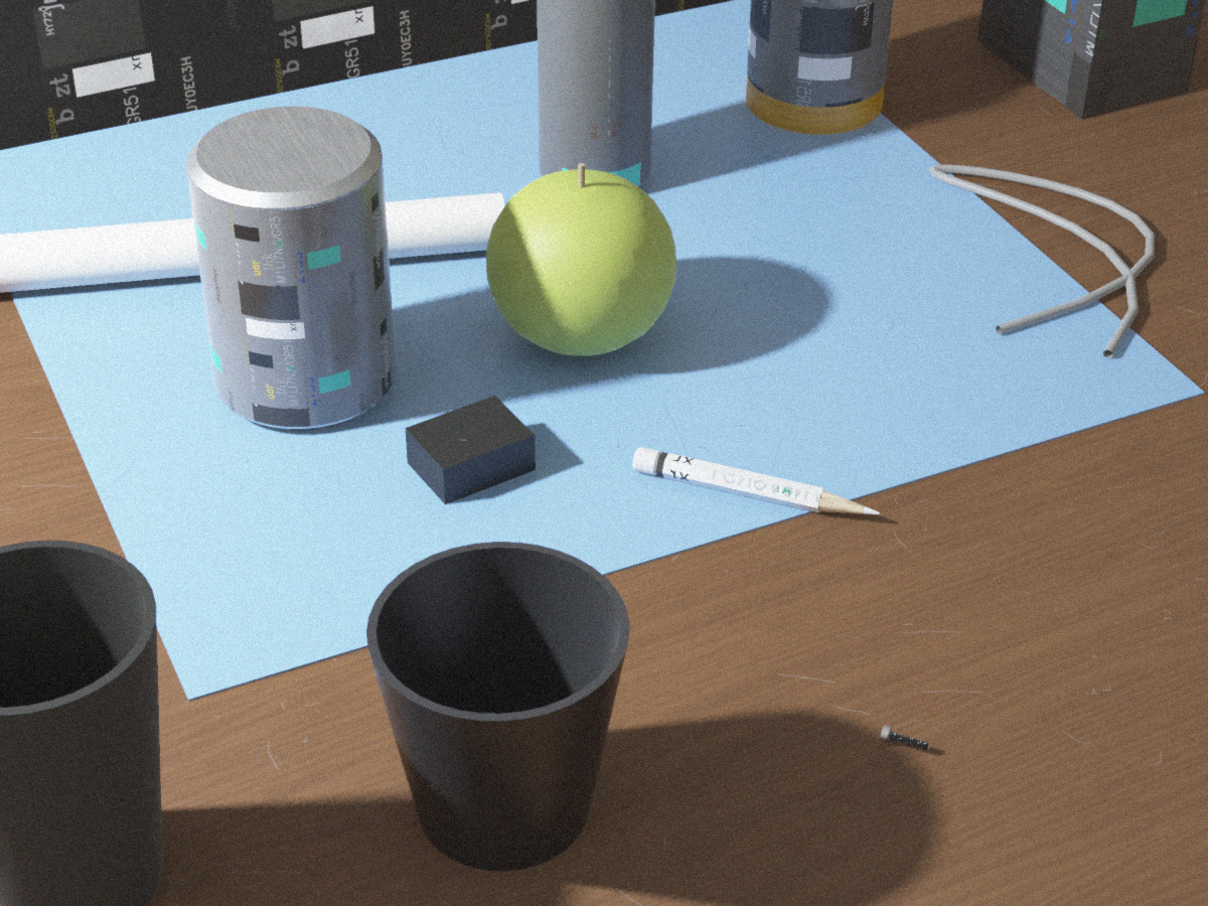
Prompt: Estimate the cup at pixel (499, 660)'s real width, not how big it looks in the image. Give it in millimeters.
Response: 73

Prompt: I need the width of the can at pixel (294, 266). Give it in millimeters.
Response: 72

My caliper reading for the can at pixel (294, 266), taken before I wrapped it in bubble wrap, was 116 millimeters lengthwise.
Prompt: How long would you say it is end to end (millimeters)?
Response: 116

